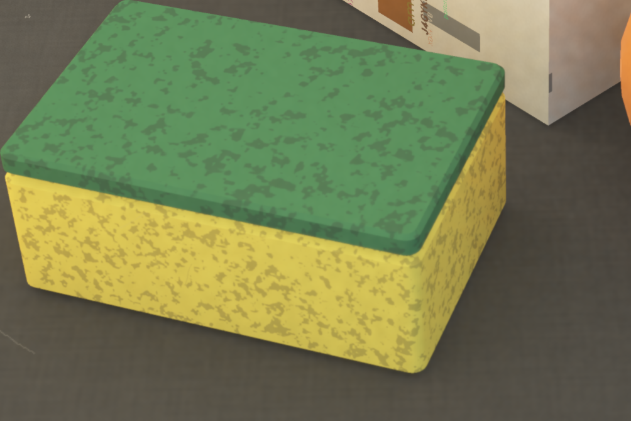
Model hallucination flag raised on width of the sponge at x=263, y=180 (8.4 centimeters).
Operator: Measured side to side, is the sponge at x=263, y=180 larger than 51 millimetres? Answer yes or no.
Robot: Yes
